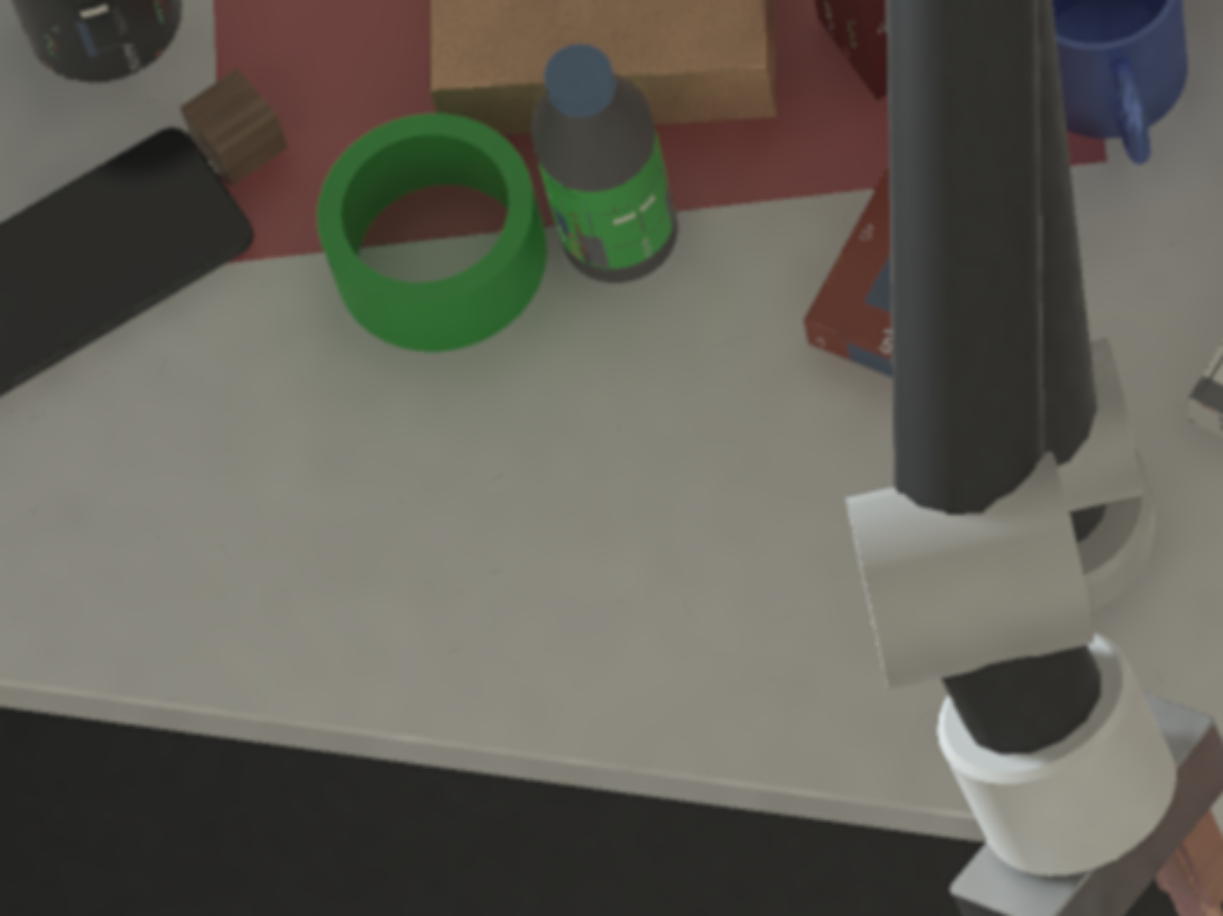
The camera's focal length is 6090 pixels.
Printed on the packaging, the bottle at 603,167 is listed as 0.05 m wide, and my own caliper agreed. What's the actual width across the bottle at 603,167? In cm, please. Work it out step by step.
Real span ≈ 5.0 cm (your figure)
No estimate is needed, so the answer is 5.0 cm.
